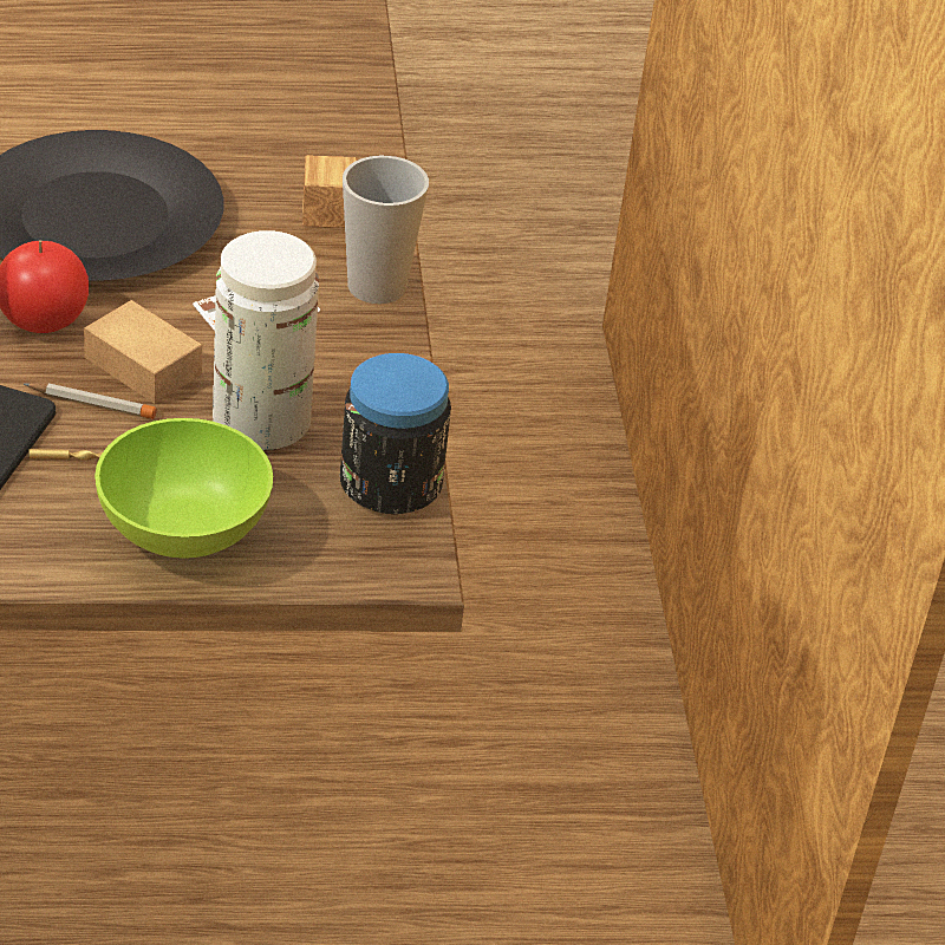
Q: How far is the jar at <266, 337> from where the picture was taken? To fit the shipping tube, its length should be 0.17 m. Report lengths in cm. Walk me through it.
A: Real size ~ 15.9 cm
Edge pixels: (260, 446), (270, 231)
Size in pixels = sqrt((270 - 260)**2 + (446 - 231)**2) = 215 px
Focal length ~ 2430 px
Depth = focal length * real size / size in pixels = 2430 * 15.9 / 215 = 179.7 cm
